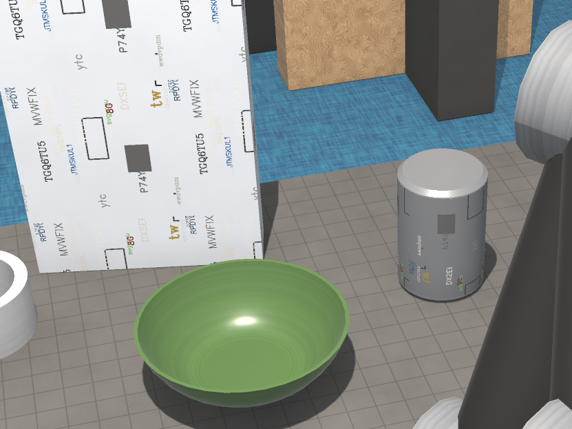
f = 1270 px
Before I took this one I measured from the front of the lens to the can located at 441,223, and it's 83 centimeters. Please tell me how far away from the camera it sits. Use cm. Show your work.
Distance = 83.0 cm, as given
There's nothing to calculate: the depth is 83.0 cm.
